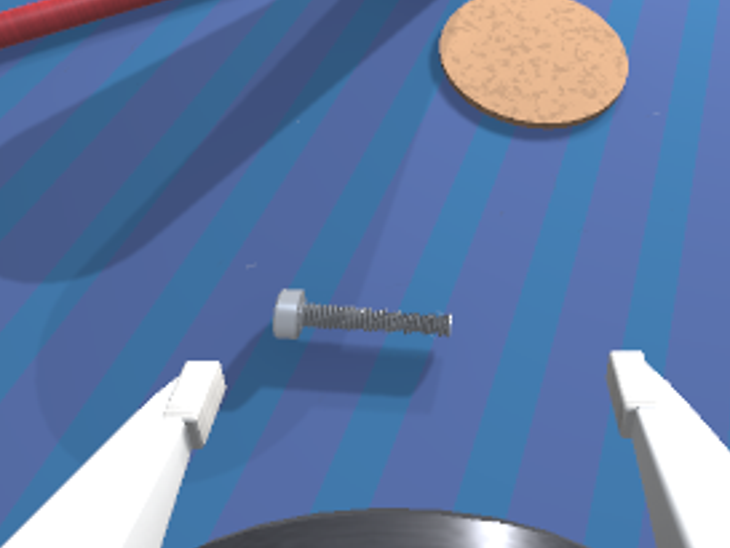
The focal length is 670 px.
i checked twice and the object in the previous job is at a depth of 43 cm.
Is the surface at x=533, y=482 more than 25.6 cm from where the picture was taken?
nope
